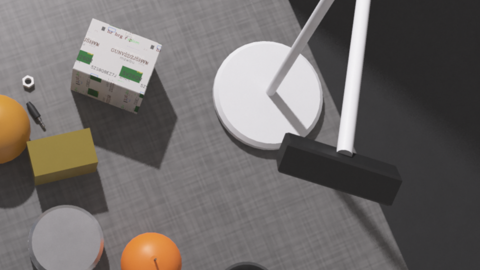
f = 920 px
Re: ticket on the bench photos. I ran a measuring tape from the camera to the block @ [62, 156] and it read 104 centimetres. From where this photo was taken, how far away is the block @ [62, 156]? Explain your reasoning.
Distance: about 104.0 cm (from the question)
So the depth is 104.0 cm.
